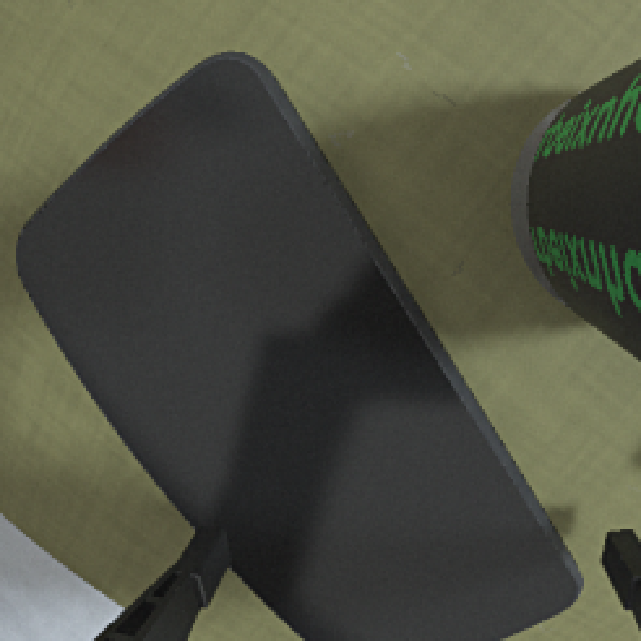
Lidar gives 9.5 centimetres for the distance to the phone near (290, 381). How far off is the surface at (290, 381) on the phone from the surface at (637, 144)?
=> around 7.3 centimetres
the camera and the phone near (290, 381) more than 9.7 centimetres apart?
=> no
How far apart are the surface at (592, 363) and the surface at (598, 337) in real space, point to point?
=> around 0.6 centimetres
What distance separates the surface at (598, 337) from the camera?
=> around 9.1 centimetres
